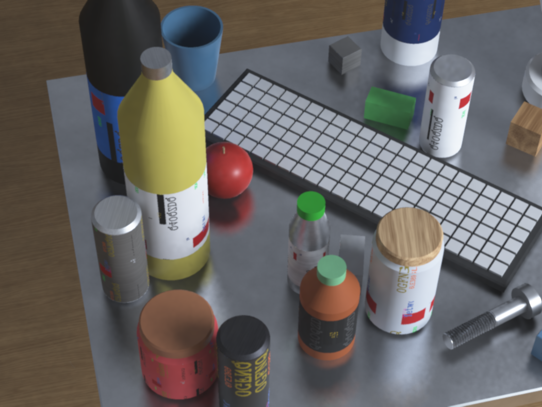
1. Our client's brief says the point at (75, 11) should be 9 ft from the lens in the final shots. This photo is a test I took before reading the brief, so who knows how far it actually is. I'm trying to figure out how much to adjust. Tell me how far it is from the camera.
Close to 8.6 ft.
